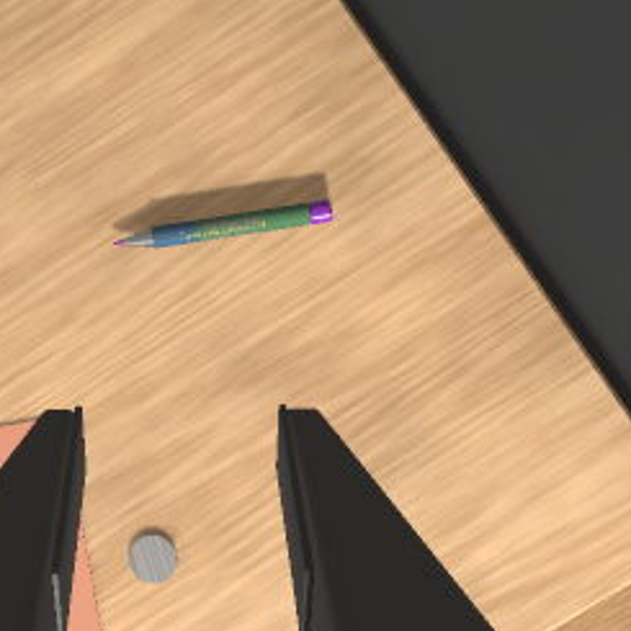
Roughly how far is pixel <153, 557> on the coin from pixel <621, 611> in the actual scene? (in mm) 863
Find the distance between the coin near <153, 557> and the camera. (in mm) 387
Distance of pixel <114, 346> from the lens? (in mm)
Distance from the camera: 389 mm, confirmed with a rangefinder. 389
